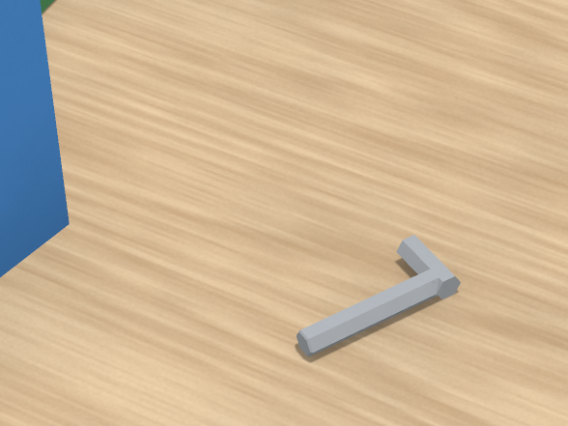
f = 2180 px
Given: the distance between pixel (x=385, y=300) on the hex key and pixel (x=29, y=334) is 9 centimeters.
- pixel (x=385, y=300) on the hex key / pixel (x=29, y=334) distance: 9 centimeters.
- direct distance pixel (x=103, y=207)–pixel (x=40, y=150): 4 centimeters.
